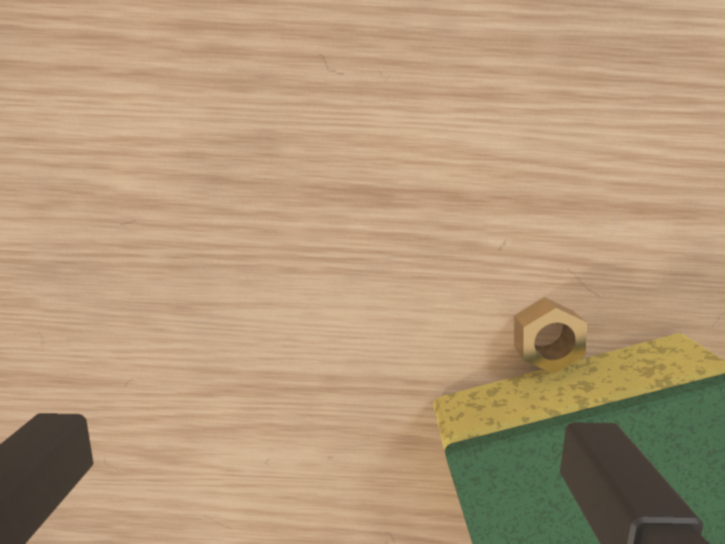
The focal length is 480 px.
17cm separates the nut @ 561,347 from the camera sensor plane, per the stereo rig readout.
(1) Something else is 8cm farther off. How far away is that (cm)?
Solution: 25cm
